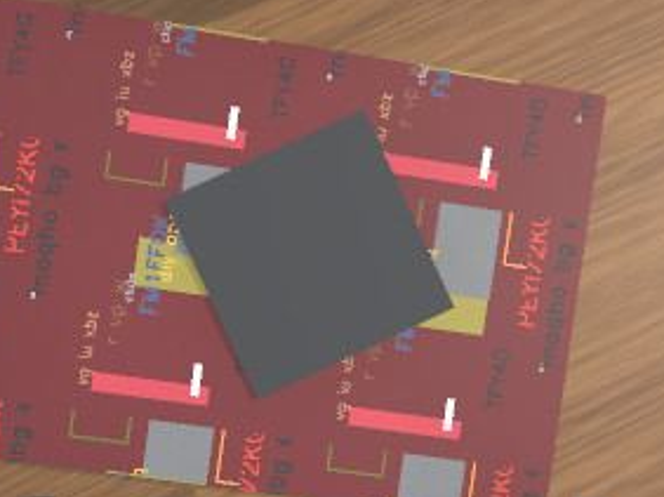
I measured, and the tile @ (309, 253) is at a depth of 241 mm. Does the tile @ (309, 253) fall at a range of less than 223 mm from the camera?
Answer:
No.
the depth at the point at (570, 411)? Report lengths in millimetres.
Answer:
266
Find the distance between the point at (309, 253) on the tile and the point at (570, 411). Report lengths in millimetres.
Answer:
120
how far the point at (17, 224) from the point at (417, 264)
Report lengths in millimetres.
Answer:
138
